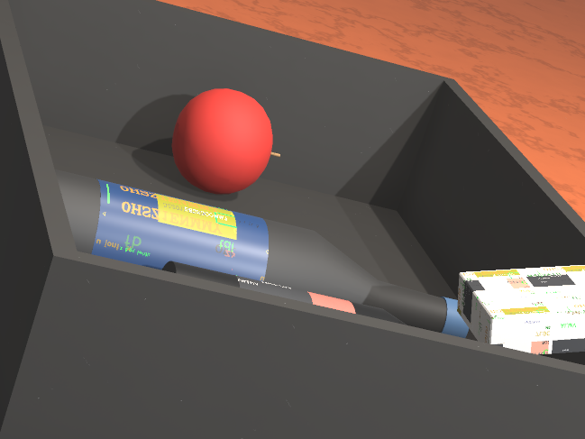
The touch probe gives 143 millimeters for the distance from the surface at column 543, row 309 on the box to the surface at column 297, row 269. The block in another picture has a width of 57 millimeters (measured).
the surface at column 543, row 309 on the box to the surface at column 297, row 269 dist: 143 millimeters
